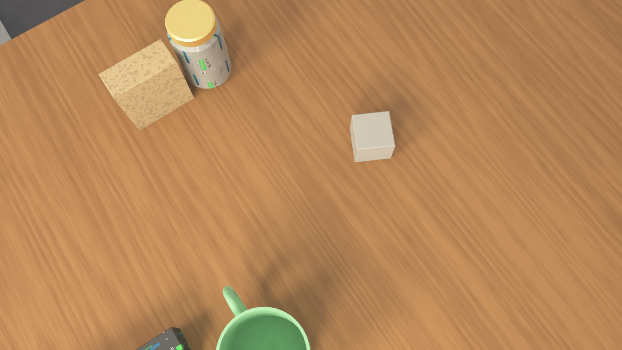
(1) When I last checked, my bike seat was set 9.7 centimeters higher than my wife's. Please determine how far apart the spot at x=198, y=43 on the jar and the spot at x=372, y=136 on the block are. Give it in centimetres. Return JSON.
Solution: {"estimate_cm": 22.1}
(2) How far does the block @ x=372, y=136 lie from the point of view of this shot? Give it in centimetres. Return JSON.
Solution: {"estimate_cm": 62.4}
